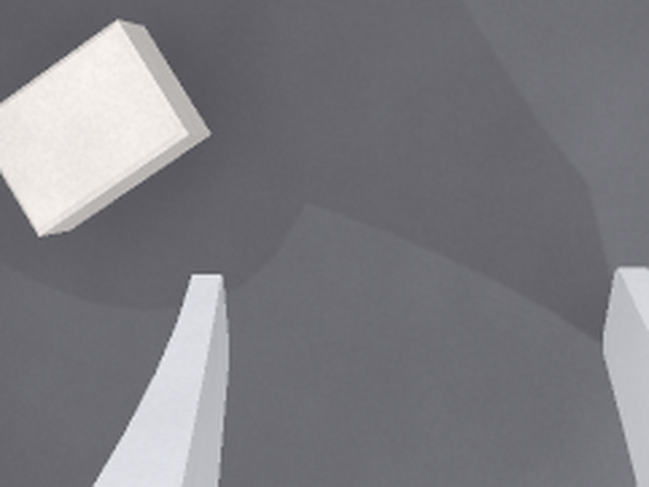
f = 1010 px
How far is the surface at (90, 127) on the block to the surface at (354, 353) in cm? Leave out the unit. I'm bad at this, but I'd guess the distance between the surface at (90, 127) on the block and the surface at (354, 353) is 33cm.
5.5
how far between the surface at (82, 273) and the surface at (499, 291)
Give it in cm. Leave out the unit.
7
